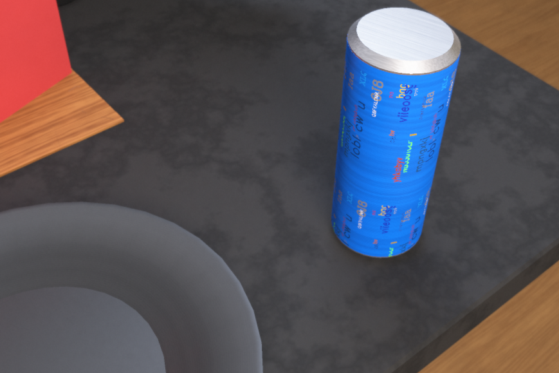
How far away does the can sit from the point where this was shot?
About 32.4 cm.
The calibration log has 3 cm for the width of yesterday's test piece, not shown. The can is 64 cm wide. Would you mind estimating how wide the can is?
64 cm can't be right. It looks like about 5 cm.
